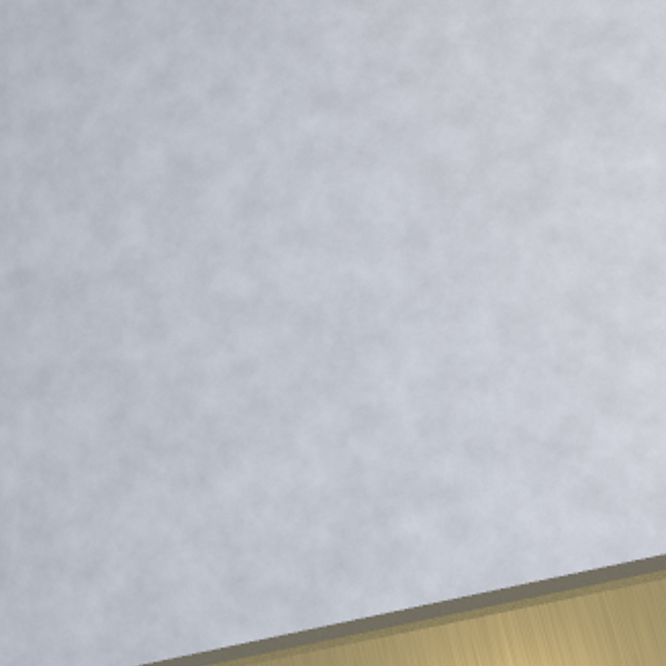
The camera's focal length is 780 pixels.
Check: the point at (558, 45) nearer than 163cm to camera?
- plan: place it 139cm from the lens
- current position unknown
yes
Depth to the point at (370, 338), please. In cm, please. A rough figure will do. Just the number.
121
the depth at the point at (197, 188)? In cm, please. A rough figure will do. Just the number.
130
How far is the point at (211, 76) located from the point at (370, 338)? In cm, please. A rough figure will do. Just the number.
52
